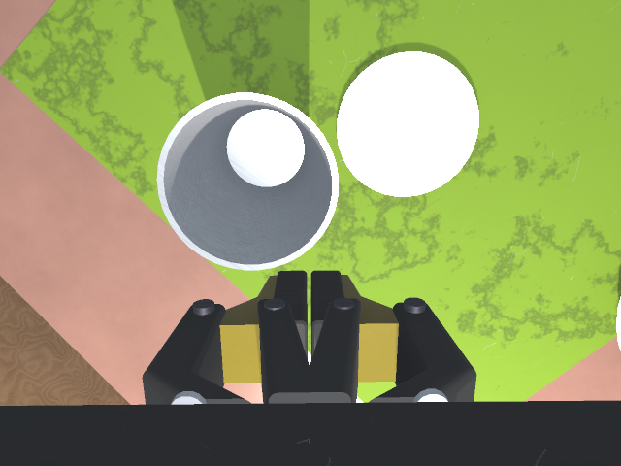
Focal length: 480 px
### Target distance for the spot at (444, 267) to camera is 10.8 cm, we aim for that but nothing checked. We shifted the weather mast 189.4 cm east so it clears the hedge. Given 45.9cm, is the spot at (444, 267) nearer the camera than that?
Yes.

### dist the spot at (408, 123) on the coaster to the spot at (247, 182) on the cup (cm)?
11.5

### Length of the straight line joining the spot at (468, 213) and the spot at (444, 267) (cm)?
4.4

